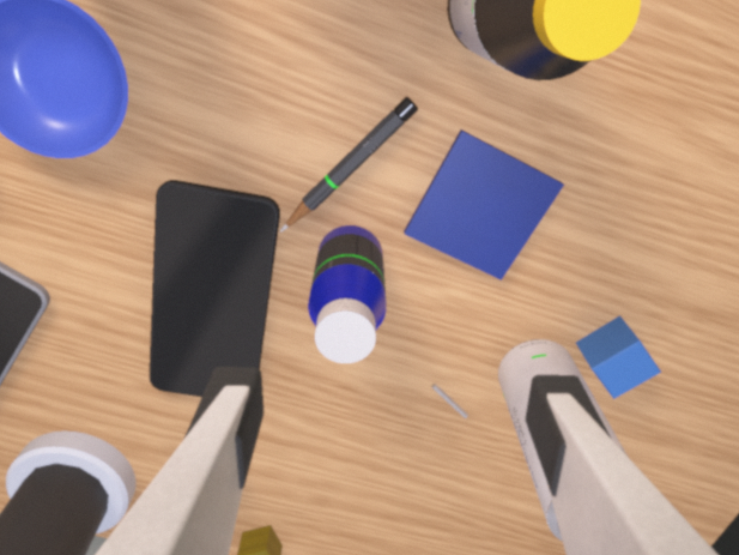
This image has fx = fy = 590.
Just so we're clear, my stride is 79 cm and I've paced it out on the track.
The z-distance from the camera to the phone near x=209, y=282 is 38 cm.
